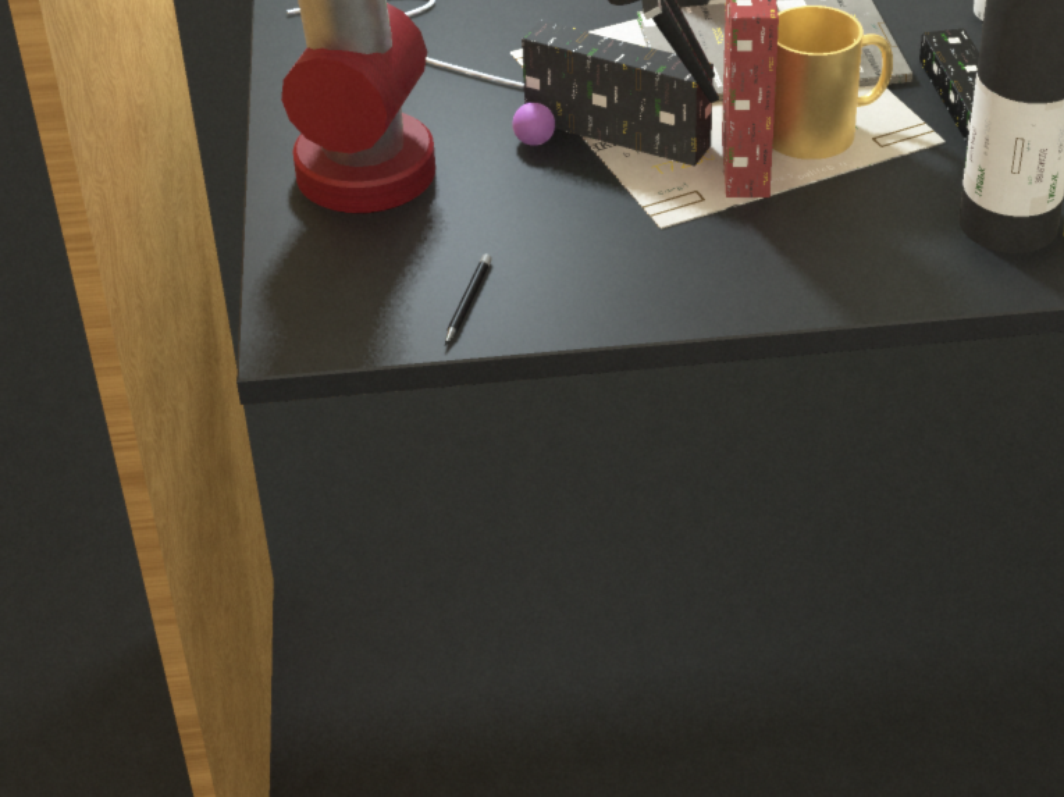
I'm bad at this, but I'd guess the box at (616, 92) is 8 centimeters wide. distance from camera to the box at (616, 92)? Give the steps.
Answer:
True size ≈ 9.9 cm
Edges: (603, 141), (629, 43)
Apparent size = sqrt((629 - 603)^2 + (141 - 43)^2) = 101 px
Focal length ≈ 1950 px
Distance from the camera = focal length * true size / apparent size = 1950 * 9.9 / 101 = 191.1 cm
